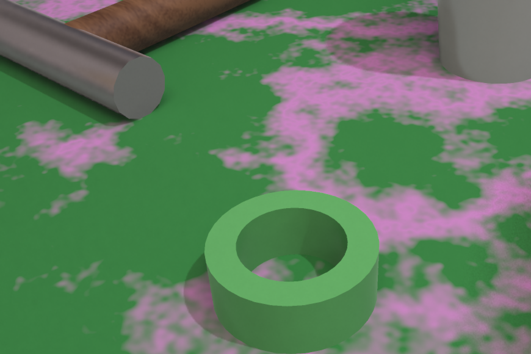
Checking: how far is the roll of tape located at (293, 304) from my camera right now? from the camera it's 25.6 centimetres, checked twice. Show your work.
Depth = 25.6 cm (as stated)
There's nothing to calculate: the depth is 25.6 cm.
